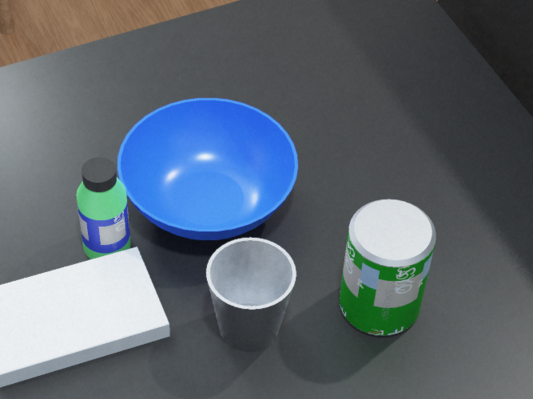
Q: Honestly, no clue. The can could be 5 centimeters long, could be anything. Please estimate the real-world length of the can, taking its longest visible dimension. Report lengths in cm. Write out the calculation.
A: Depth ≈ 106.8 cm
Endpoints: (372, 333), (398, 200)
Size in the image = √((398 − 372)² + (333 − 200)²) = 136 px
Focal length ≈ 1220 px
Actual size = depth × size in the image ÷ focal length = 106.8 × 136 ÷ 1220 = 11.9 cm
